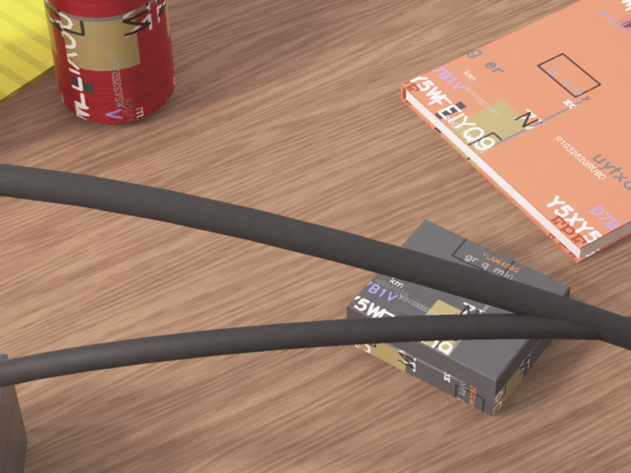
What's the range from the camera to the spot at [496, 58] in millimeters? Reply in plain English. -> Around 967 mm.
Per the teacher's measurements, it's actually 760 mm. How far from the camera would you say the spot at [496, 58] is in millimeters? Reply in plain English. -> It's 760 mm away.
